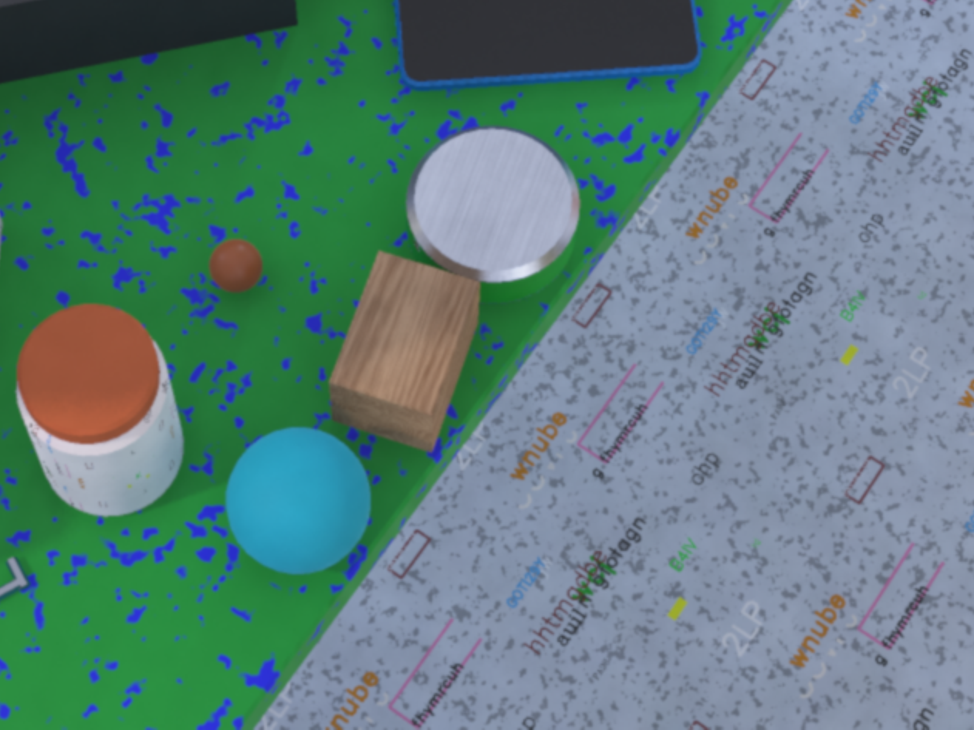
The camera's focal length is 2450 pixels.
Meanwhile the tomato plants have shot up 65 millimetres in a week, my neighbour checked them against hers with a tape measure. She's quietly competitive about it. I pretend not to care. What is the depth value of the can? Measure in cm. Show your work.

True span ≈ 8.8 cm
Edge pixels: (418, 162), (568, 258)
Span in the image = √((568 − 418)² + (258 − 162)²) = 178 px
Distance = focal length × true span / span in the image = 2450 × 8.8 / 178 = 121.1 cm
